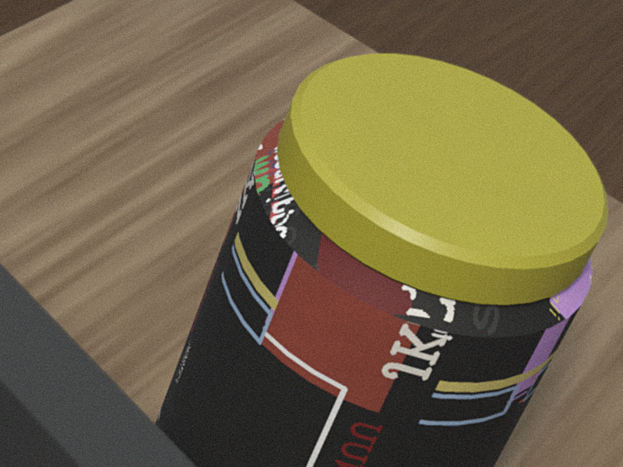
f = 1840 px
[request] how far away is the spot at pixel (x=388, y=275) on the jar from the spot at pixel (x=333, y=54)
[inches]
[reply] From the spot at pixel (x=388, y=275) on the jar to the spot at pixel (x=333, y=54) it is 13.8 inches.
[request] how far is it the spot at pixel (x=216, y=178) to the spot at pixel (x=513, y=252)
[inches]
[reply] In the real scene, the spot at pixel (x=216, y=178) and the spot at pixel (x=513, y=252) are separated by 10.3 inches, point to point.
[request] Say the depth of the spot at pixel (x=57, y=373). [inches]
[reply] The spot at pixel (x=57, y=373) is at a depth of 9.3 inches.
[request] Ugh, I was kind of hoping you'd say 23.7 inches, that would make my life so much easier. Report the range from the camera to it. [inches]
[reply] The spot at pixel (x=57, y=373) sits 9.3 inches from the camera.
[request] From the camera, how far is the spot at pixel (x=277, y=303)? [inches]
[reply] Along the camera's viewing axis, the spot at pixel (x=277, y=303) is 17 inches out.
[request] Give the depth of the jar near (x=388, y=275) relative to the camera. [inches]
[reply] Seen from the camera, the jar near (x=388, y=275) lies at a depth of 16.3 inches.
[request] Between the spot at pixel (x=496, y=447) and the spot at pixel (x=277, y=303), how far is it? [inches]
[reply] Between the spot at pixel (x=277, y=303) and the spot at pixel (x=496, y=447), the distance is 2.9 inches.
